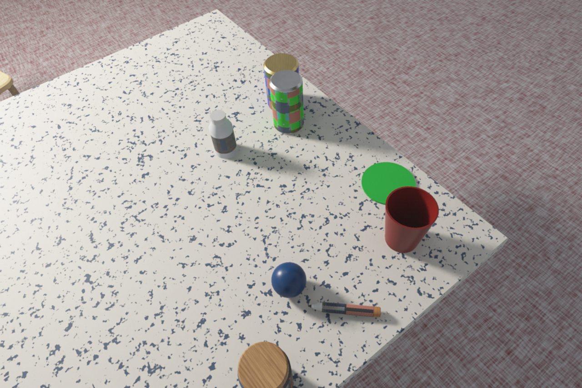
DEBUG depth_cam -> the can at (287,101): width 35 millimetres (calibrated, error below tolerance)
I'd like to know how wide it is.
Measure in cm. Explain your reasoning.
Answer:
Actual size ≈ 3.5 cm (given)
So the width is 3.5 cm.
